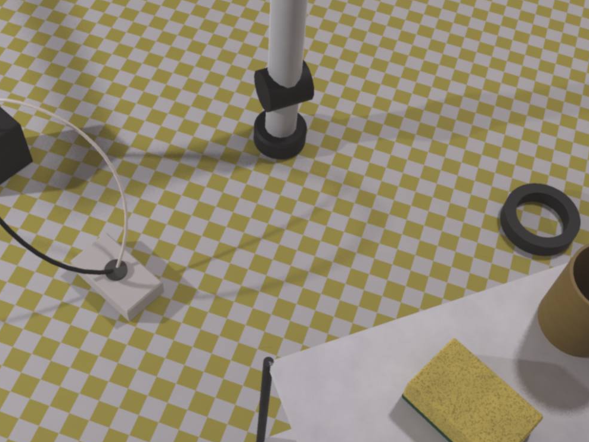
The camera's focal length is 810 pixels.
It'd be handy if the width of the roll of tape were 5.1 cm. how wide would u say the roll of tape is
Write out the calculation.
Distance ≈ 114.2 cm
Endpoints: (505, 202), (574, 237)
Apparent size = √((574 - 505)² + (237 - 202)²) = 77 px
Real size = distance × apparent size / focal length = 114.2 × 77 / 810 = 10.9 cm
